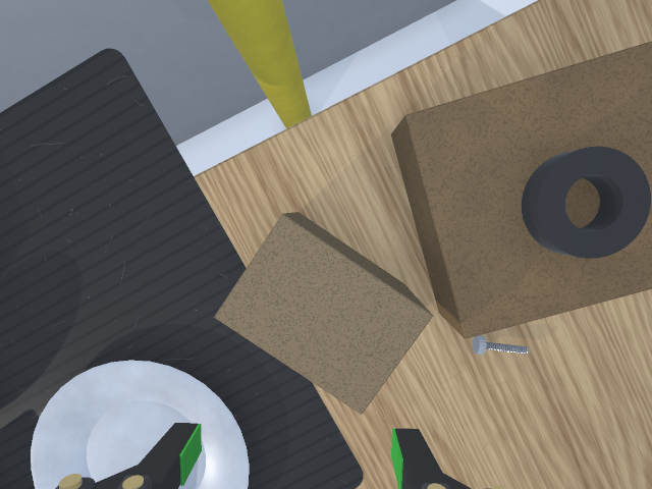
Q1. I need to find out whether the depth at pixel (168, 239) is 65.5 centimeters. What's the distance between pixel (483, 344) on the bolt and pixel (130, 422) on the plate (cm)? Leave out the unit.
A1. 29.2

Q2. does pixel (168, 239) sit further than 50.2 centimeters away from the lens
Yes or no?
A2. no

